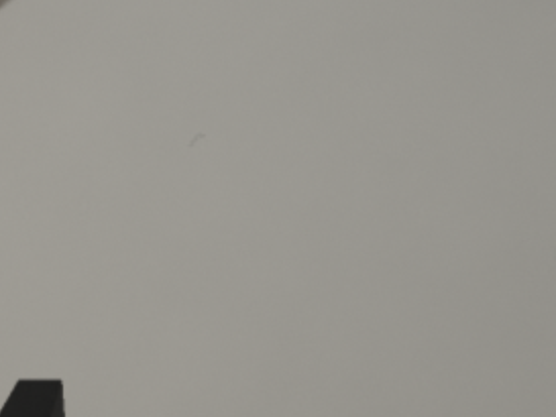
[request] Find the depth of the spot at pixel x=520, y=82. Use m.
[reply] In camera coordinates, the spot at pixel x=520, y=82 has a depth of 0.222 m.
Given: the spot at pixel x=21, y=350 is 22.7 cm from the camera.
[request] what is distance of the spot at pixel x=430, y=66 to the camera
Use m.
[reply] The camera is separated from the spot at pixel x=430, y=66 by 0.223 m.
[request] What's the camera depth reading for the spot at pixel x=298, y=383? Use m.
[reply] The scene depth at the spot at pixel x=298, y=383 is 0.219 m.
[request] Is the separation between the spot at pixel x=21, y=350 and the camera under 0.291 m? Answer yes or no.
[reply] Yes.
